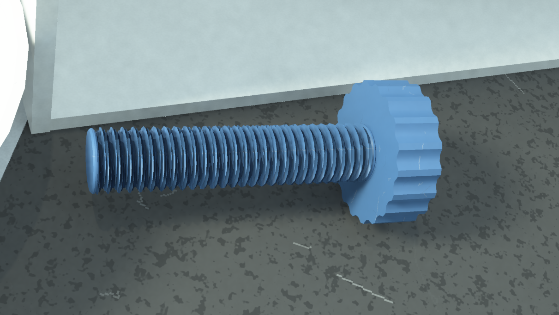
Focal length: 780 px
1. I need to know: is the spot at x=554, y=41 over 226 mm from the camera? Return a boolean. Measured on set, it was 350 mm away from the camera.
True
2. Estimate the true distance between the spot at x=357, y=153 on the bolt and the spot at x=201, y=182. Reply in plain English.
It comes to 50 mm.
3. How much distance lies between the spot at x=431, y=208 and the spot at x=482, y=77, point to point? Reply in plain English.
80 mm
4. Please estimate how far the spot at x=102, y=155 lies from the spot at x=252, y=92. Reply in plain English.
It comes to 77 mm.
